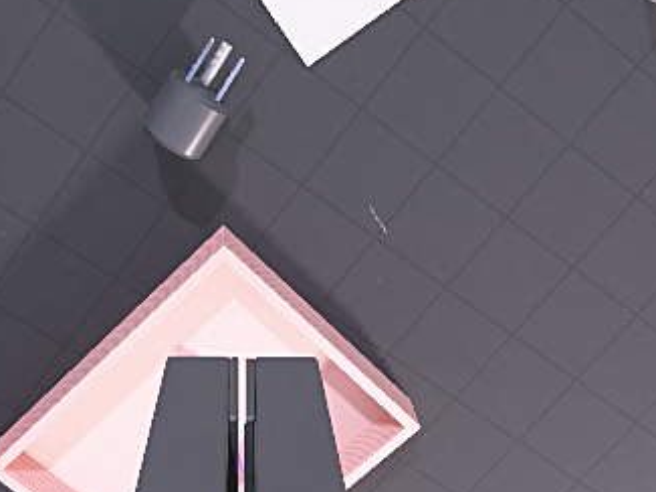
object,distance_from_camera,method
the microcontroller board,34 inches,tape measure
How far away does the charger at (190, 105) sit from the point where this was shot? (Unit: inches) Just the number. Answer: 13
